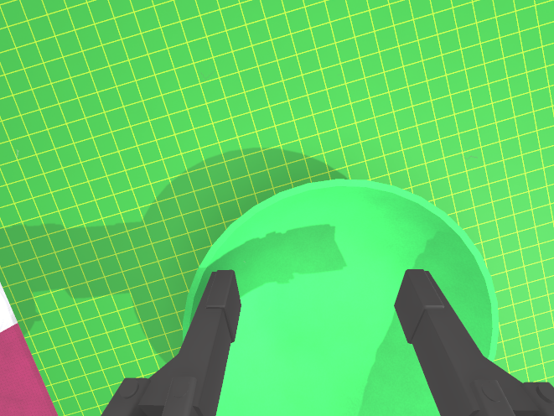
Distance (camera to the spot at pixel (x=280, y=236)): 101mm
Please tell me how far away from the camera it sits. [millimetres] 101mm.
